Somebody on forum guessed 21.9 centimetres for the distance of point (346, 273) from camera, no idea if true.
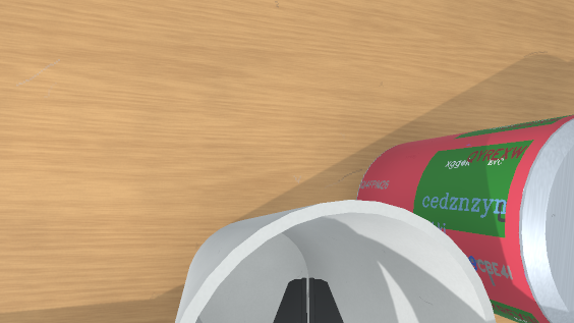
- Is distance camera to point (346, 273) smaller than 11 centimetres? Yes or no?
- no
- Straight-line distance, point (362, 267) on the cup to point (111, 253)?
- I'd say 10.8 centimetres.
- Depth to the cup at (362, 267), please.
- I'd estimate 15.4 centimetres.
